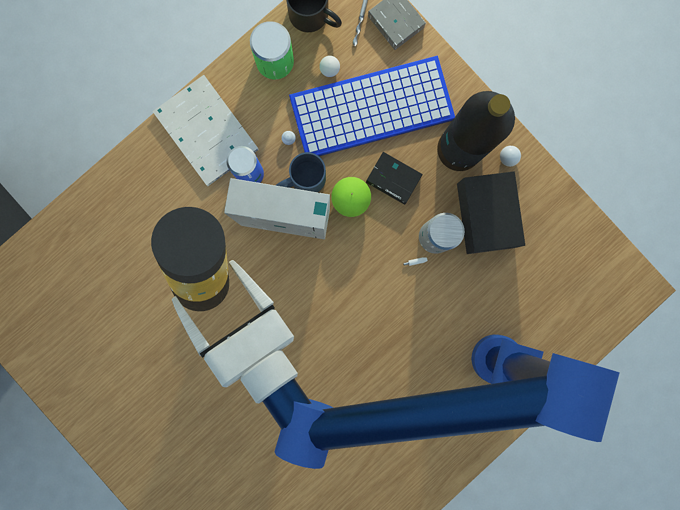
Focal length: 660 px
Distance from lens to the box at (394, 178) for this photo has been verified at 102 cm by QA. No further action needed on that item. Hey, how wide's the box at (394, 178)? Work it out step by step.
Distance from the camera ≈ 102.0 cm (given)
Endpoints: (374, 166), (414, 189)
Apparent size = √((414 - 374)² + (189 - 166)²) = 46 px
Physical size = distance from the camera × apparent size / focal length = 102.0 × 46 / 660 = 7.1 cm
